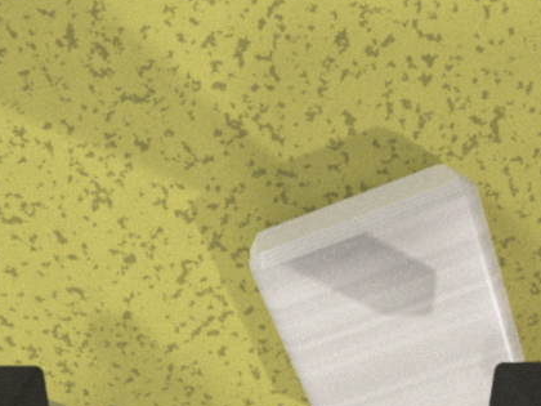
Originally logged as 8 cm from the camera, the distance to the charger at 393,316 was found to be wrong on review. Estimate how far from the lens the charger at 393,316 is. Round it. 9 cm
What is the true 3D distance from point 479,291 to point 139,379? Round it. 7 cm
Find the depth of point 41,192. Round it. 10 cm
